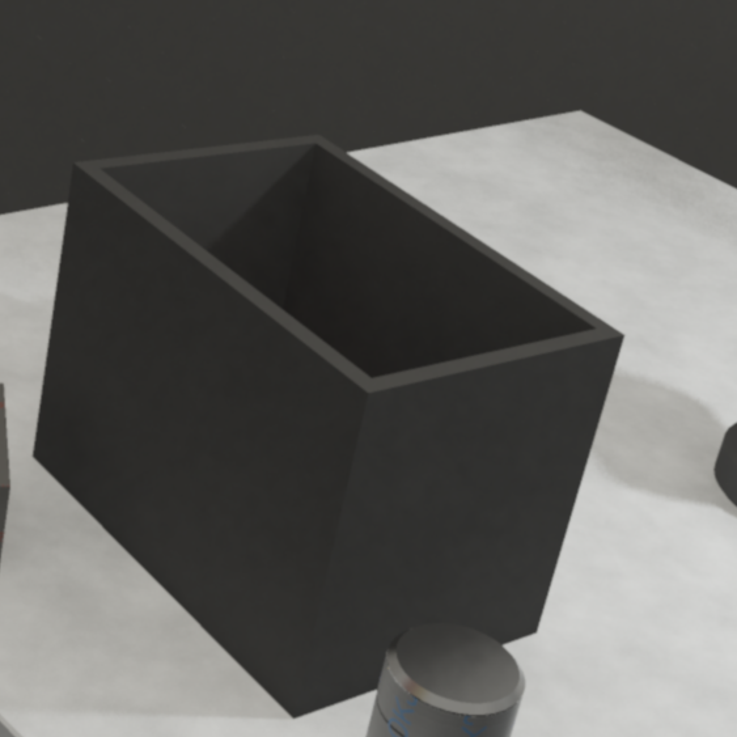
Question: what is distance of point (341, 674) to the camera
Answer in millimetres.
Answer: 1102

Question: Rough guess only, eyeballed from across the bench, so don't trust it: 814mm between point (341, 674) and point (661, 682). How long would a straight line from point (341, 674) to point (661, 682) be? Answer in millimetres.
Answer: 225

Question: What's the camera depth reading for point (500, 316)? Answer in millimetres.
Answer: 1179

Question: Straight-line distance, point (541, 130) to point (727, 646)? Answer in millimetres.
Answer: 921

